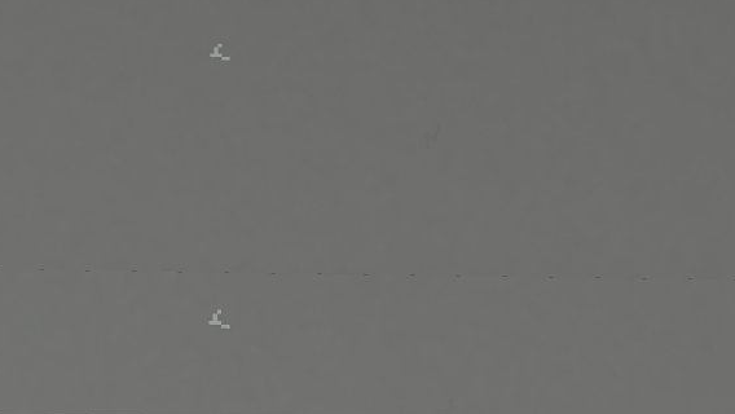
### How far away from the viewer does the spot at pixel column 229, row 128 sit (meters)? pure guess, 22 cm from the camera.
0.241

